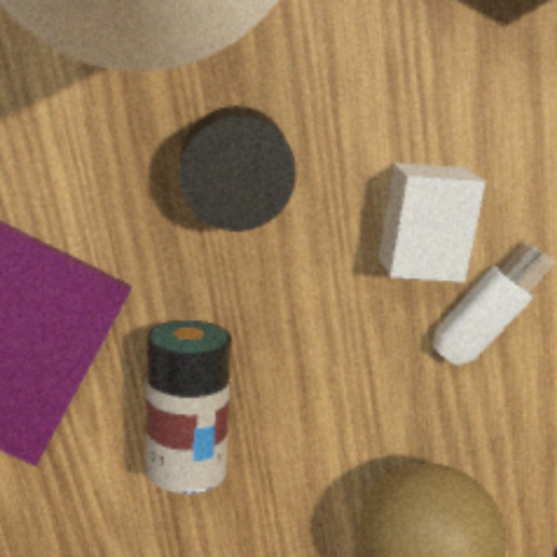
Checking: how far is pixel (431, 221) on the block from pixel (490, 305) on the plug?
47 millimeters
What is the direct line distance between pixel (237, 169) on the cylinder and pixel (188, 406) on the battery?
90 millimeters
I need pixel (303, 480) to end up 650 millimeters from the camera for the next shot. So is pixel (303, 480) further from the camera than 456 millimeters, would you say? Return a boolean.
False
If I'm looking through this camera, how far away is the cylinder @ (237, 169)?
290 millimeters
